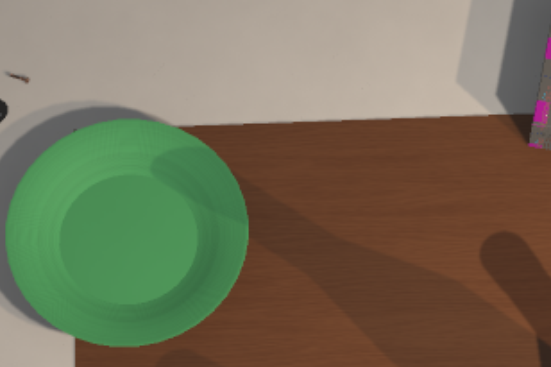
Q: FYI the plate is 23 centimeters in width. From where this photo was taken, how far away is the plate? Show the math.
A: Actual span = 23.0 cm, as given
Edge pixels: (6, 233), (247, 233)
Apparent span = 247 − 6 = 241 px
Focal length ≈ 2680 px
Distance = focal length × actual span / apparent span = 2680 × 23.0 / 241 = 255.8 cm
